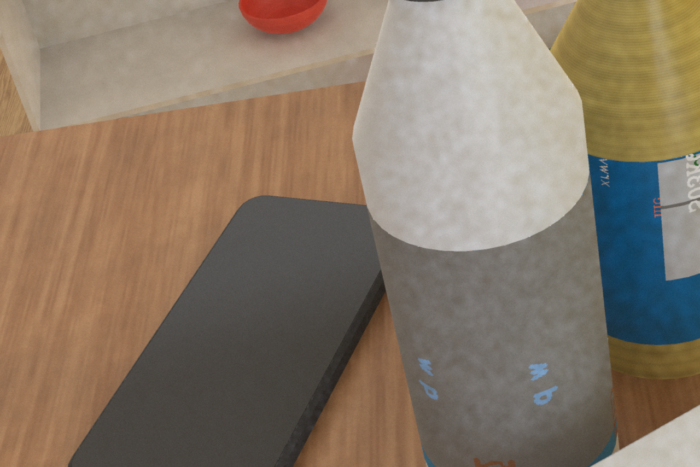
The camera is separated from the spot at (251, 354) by 0.494 metres.
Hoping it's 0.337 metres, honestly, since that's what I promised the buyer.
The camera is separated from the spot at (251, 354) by 0.494 metres.
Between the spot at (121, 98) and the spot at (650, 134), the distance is 1.211 metres.
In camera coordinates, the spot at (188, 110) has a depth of 0.635 metres.
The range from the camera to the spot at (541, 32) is 1.782 metres.
